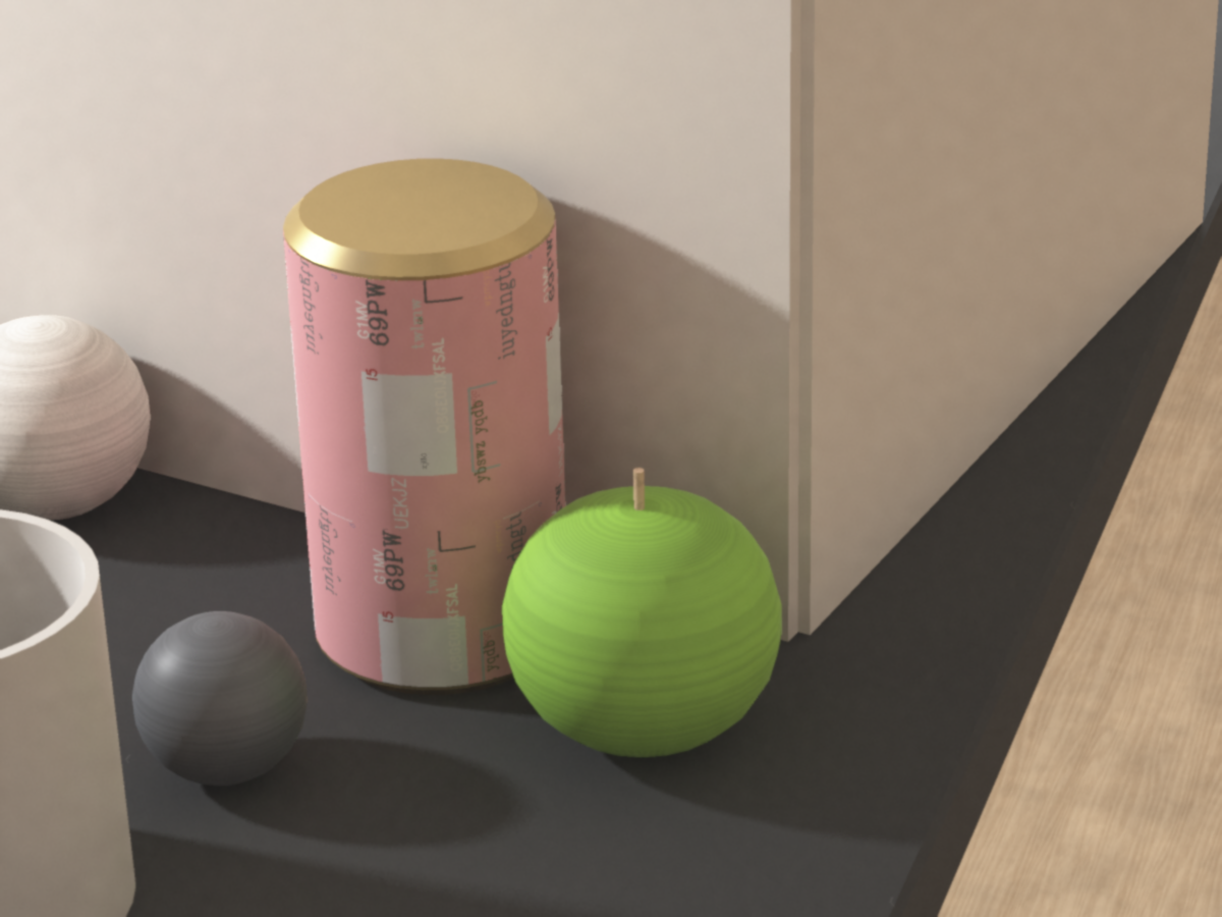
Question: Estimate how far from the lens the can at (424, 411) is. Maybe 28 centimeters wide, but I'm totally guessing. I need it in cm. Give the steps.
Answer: Real size ≈ 6.5 cm
Endpoints: (299, 431), (562, 422)
Apparent size = √((562 - 299)² + (431 - 422)²) = 263 px
Focal length ≈ 3110 px
Distance from the camera = focal length × real size / apparent size = 3110 × 6.5 / 263 = 76.9 cm
